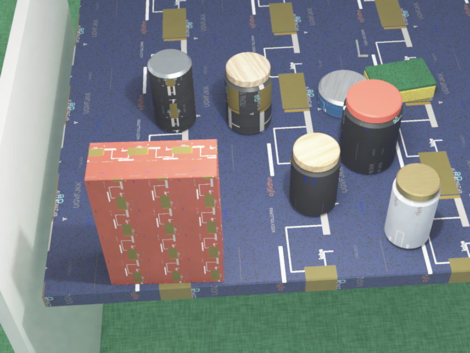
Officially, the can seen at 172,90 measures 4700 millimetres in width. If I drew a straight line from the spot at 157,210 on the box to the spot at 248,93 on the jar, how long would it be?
Approximately 300 millimetres.
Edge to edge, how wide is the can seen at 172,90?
Roughly 64 millimetres. The 4700 millimetres figure must have the wrong number or unit.
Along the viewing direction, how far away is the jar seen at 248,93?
Approximately 1142 millimetres.
